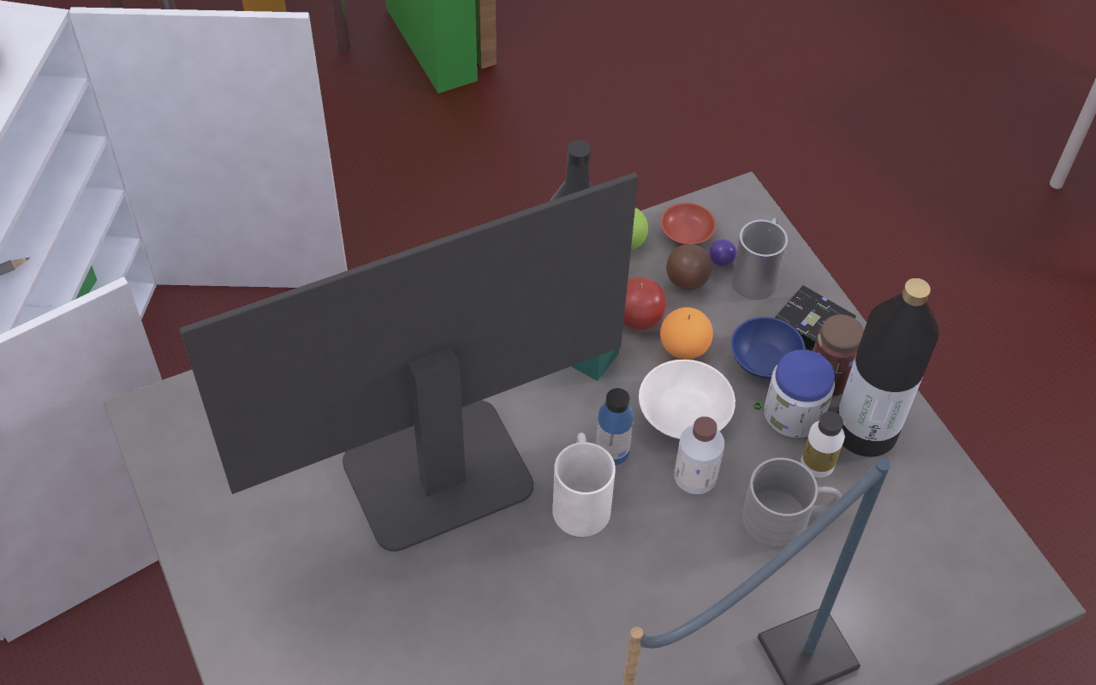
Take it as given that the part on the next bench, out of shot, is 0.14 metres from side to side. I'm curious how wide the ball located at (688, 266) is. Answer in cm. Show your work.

Depth ≈ 204.4 cm
Endpoints: (666, 267), (711, 267)
Size in pixels = 711 - 666 = 45 px
Focal length ≈ 1420 px
True size = depth · size in pixels / focal length = 204.4 · 45 / 1420 = 6.5 cm
